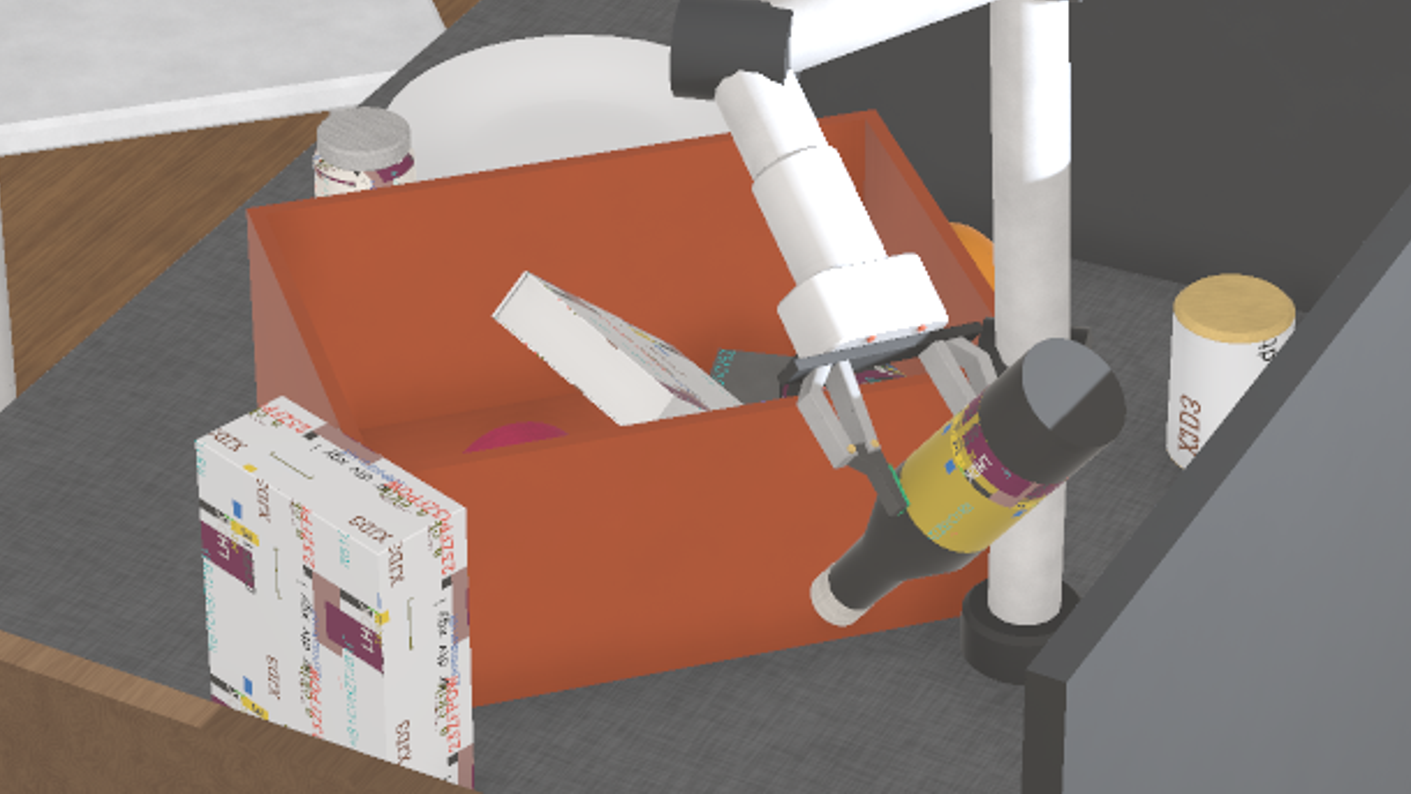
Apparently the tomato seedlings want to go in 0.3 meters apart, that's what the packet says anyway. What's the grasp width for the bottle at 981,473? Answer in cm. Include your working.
Depth ≈ 250.8 cm
Opposite edges: (924, 445), (1002, 533)
Apparent size = √((1002 - 924)² + (533 - 445)²) = 118 px
Focal length ≈ 5070 px
True size = depth · apparent size / focal length = 250.8 · 118 / 5070 = 5.8 cm
